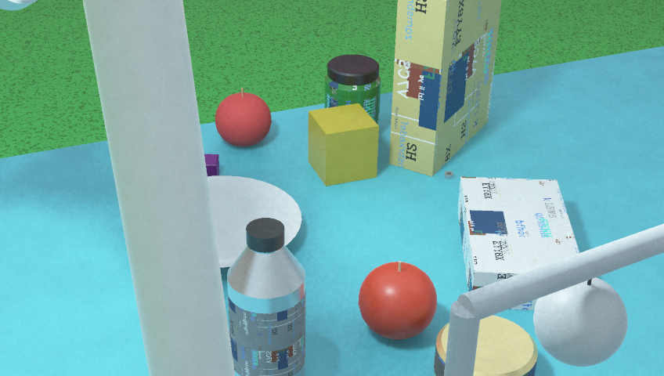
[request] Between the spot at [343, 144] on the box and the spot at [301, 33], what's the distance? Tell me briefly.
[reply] ~2.504 m
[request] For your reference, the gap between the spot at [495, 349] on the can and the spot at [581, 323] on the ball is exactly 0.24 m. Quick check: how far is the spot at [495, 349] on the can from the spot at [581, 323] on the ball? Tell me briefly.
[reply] 0.24 m
